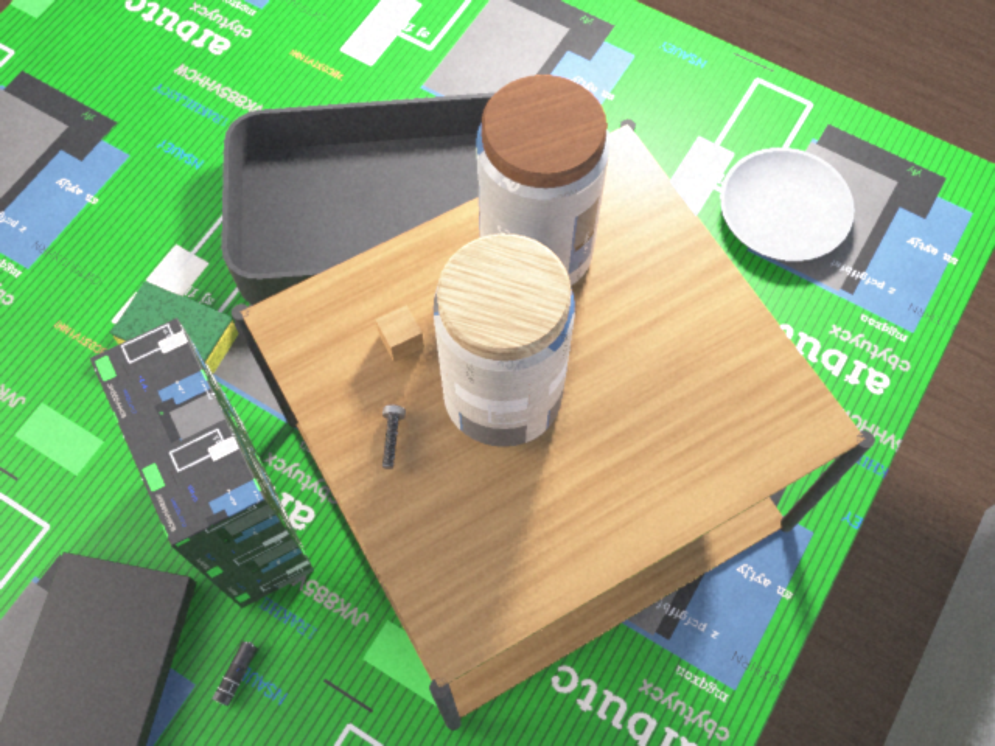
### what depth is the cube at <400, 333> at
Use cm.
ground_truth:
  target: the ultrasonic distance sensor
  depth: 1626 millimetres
71.2 cm.

